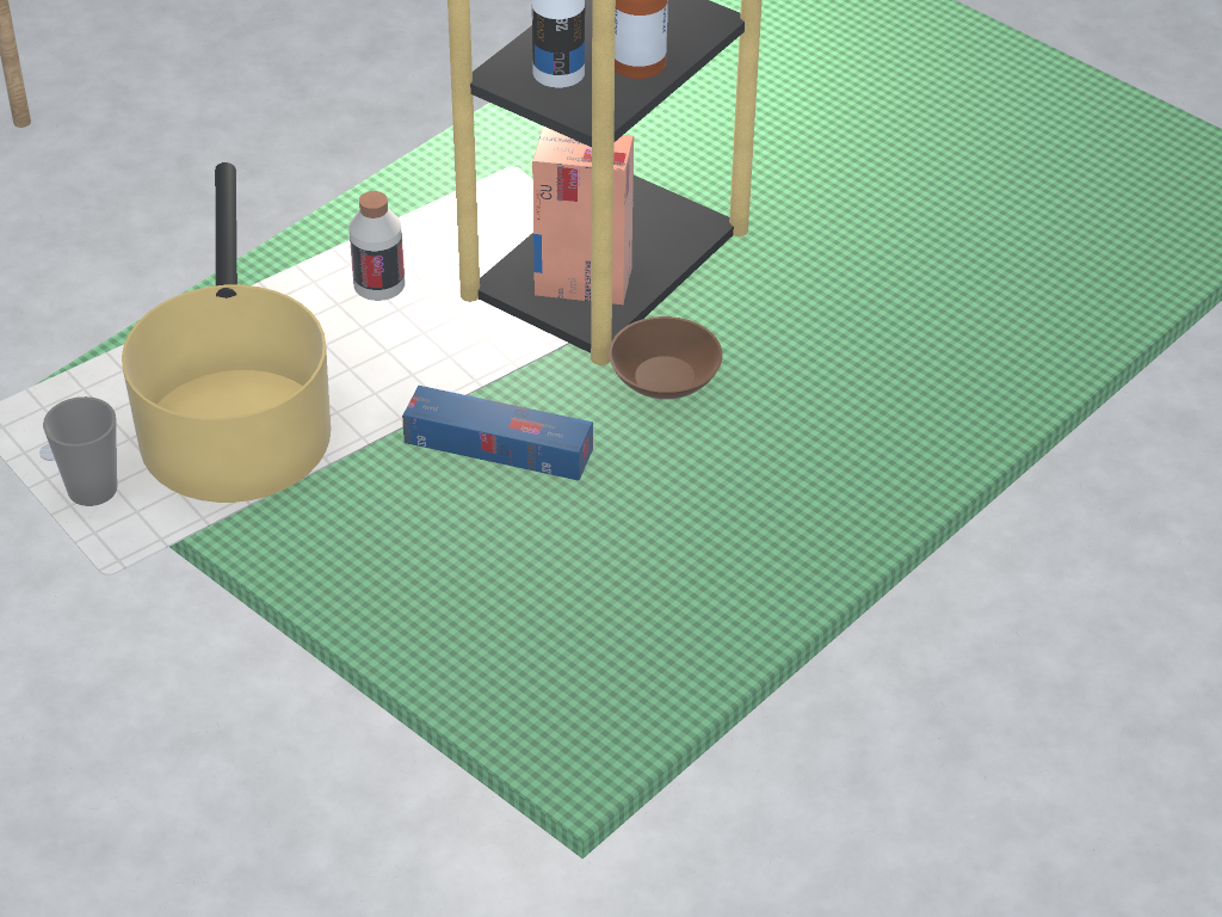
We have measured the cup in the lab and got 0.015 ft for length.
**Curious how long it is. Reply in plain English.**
Roughly 0.3 ft. The 0.015 ft figure must have the wrong number or unit.

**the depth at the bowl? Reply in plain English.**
Its depth is about 8.7 ft.

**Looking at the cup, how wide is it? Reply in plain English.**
It measures about 0.2 ft.

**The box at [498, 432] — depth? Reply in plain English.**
About 8.2 ft.

